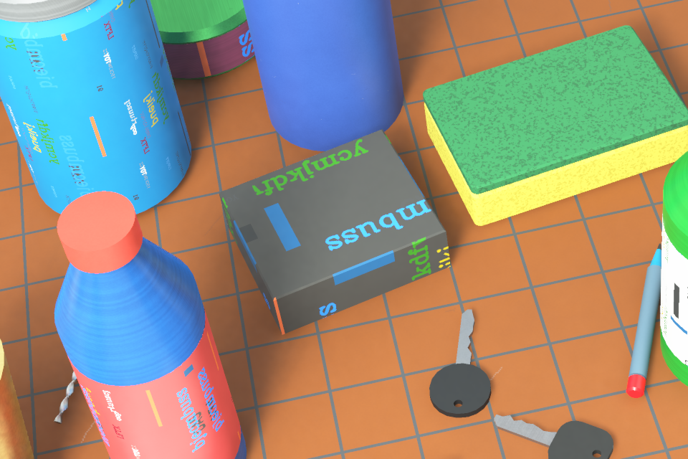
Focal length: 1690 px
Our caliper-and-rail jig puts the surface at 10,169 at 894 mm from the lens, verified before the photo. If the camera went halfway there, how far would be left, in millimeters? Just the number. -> 447
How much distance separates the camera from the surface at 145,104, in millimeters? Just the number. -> 813
